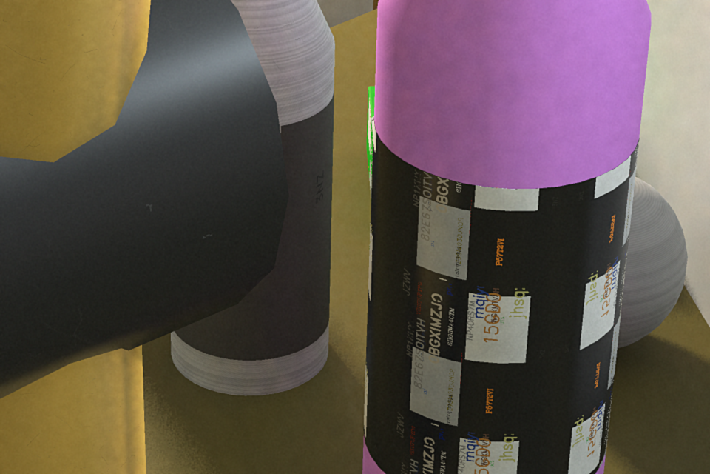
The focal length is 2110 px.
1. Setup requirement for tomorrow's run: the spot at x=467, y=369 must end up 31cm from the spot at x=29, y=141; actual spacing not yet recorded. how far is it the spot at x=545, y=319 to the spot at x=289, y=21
14.8cm
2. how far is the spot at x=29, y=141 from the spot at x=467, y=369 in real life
19.3cm
